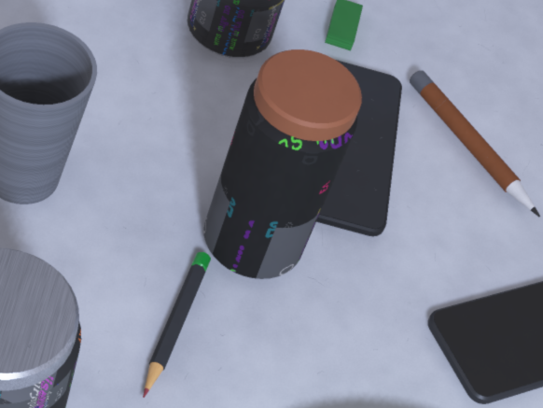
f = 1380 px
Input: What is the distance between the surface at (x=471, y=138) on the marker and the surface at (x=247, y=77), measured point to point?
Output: Around 16.9 cm, point to point.
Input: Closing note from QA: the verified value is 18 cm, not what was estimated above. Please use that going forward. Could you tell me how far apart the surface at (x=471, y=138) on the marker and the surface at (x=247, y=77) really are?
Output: I get 18 cm.
